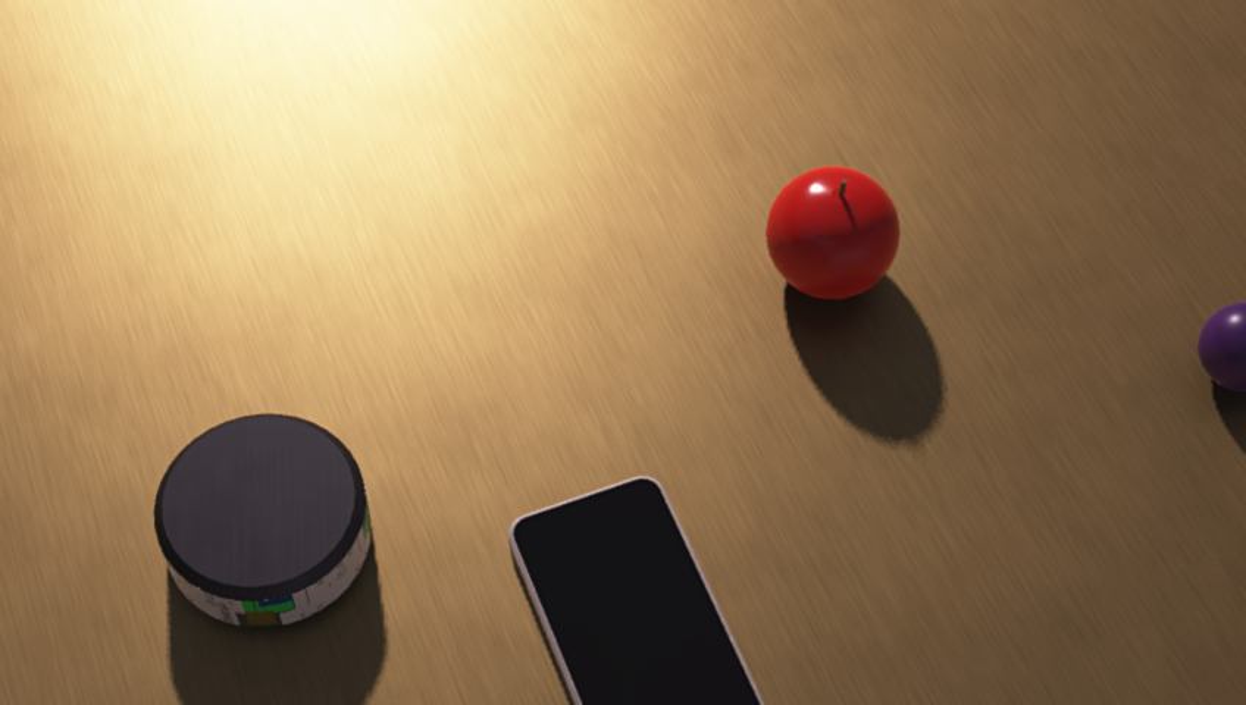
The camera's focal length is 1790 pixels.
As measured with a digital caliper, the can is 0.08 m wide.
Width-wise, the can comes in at 0.08 m.
